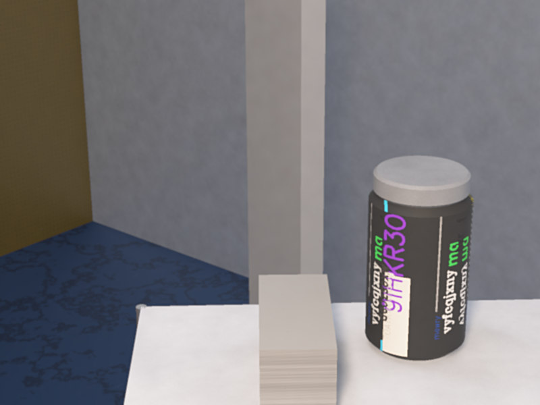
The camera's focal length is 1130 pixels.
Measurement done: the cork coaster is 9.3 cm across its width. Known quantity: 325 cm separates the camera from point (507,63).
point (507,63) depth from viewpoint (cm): 325
